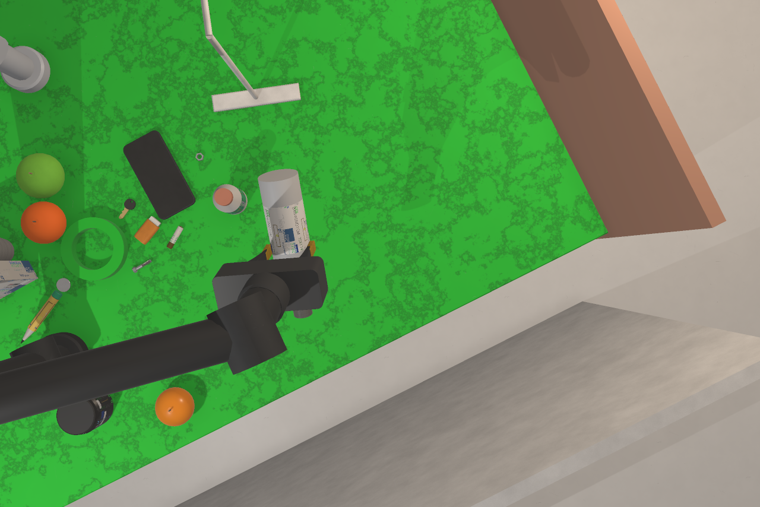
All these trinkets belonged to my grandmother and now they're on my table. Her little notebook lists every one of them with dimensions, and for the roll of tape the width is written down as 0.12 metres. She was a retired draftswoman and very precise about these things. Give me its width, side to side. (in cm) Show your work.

Real size = 12.0 cm, as given
There's nothing to calculate: the width is 12.0 cm.
